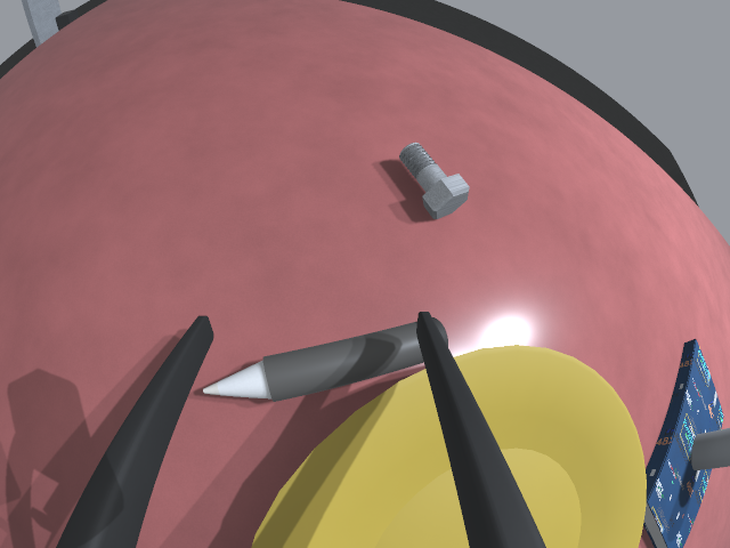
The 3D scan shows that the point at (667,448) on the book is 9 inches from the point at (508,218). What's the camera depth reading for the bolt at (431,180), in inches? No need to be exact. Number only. 7
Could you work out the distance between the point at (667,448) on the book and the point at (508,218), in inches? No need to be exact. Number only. 9
